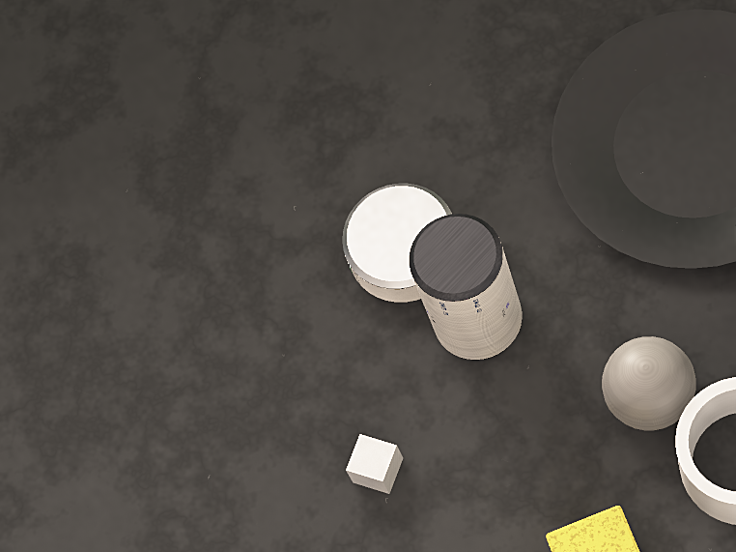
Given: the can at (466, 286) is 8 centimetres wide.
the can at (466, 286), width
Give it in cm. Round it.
In reality, the can at (466, 286) is 8 centimetres wide.
